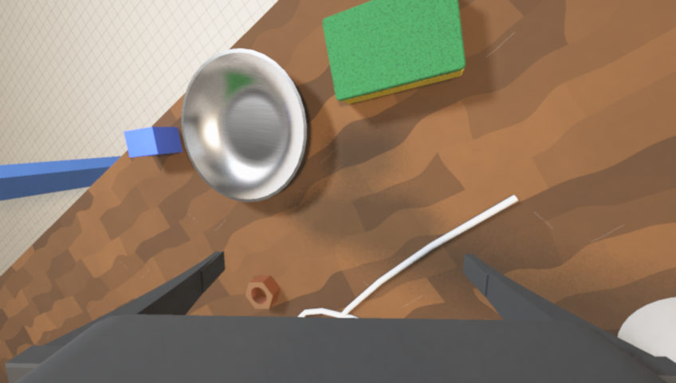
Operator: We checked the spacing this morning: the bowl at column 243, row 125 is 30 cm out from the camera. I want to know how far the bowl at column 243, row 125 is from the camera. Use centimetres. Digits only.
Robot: 30
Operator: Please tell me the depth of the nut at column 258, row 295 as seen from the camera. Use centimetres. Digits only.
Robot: 33.5
